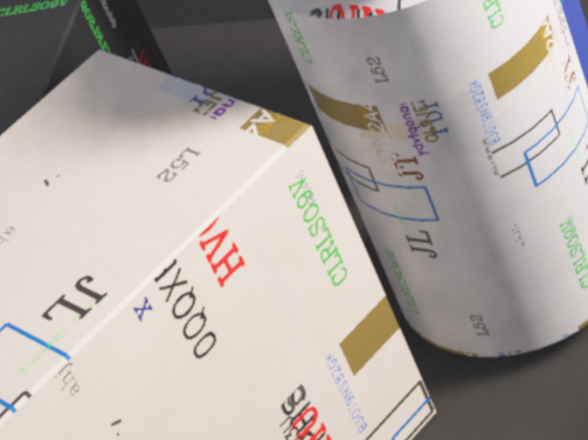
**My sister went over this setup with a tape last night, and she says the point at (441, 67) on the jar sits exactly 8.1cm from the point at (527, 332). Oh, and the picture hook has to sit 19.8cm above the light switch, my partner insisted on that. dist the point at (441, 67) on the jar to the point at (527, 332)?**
8.1cm

